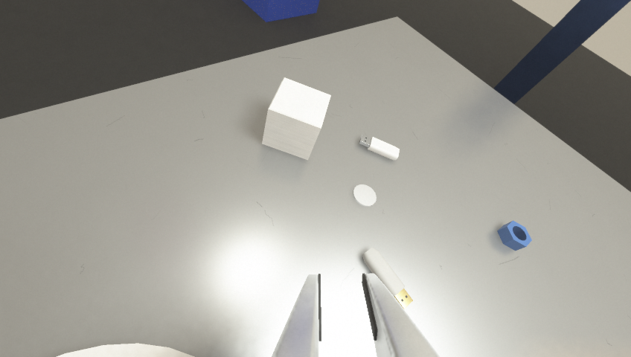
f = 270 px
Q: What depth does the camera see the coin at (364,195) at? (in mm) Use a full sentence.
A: Seen from the camera, the coin at (364,195) lies at a depth of 277 millimeters.
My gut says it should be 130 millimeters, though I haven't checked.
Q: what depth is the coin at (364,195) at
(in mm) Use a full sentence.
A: The range from the camera to the coin at (364,195) is 277 millimeters.
